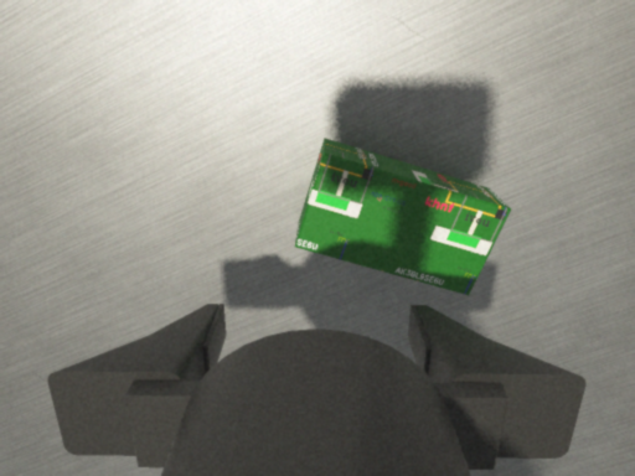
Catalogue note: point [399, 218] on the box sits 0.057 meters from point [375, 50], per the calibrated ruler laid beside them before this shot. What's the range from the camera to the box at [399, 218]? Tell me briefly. 0.154 meters.
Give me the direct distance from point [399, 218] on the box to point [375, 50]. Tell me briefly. Straight line: 0.057 meters.
